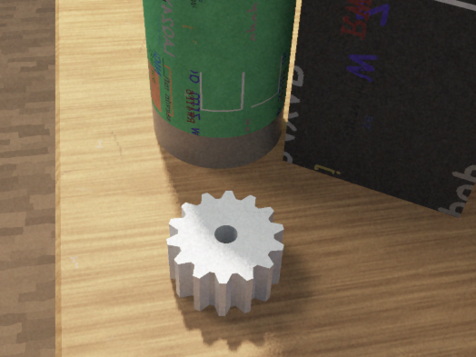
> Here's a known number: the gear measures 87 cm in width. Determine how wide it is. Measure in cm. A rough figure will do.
It looks closer to 3 cm, so I'd double-check that 87 cm.
